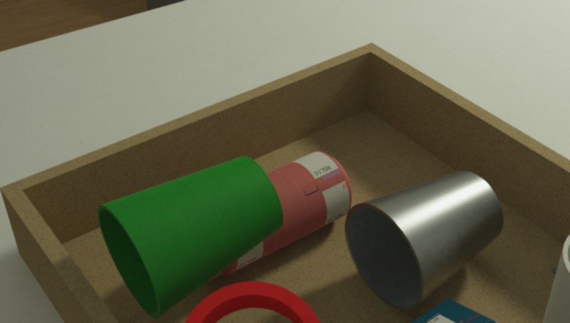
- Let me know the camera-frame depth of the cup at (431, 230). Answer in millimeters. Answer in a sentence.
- The cup at (431, 230) has a depth from the camera of 589 millimeters.
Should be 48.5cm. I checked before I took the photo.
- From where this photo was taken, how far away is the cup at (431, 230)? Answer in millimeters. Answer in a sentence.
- Seen from the camera, the cup at (431, 230) lies at a depth of 485 millimeters.
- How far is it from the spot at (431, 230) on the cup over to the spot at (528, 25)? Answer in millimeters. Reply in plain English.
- Straight-line distance, the spot at (431, 230) on the cup to the spot at (528, 25): 428 millimeters.
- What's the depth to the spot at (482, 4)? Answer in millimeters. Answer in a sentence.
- The camera is separated from the spot at (482, 4) by 875 millimeters.
